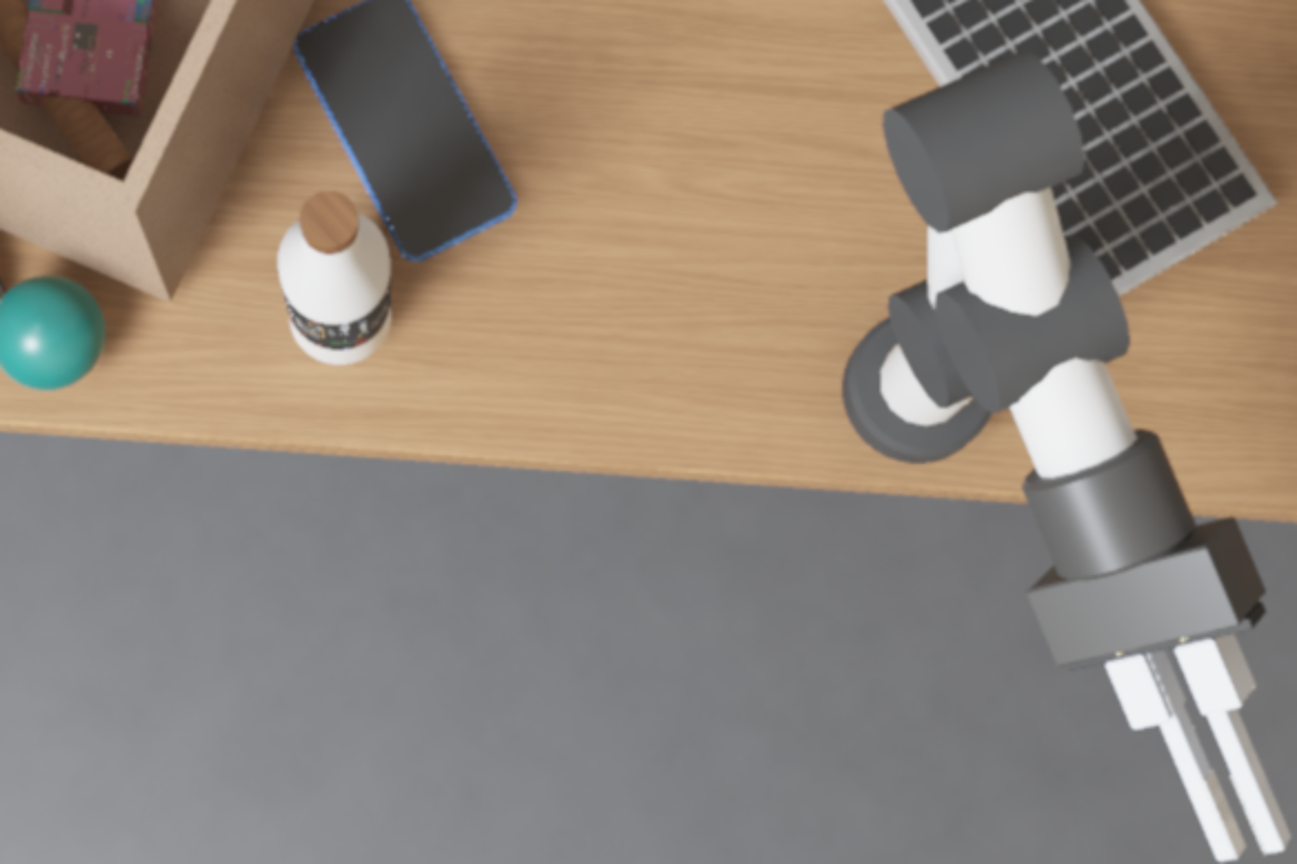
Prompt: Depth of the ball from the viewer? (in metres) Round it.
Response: 1.6 m

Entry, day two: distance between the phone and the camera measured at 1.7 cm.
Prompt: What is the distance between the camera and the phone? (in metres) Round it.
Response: 1.7 cm can't be right. It looks like about 1.7 m.

